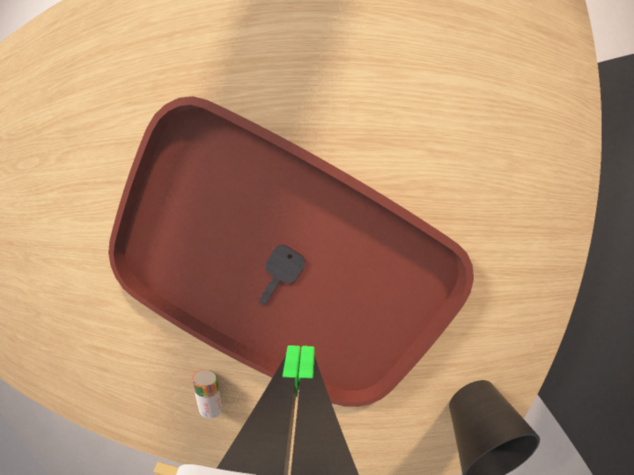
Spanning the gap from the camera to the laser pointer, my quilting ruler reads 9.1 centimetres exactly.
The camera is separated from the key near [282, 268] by 23.1 centimetres.
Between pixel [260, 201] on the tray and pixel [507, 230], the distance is 20.9 centimetres.
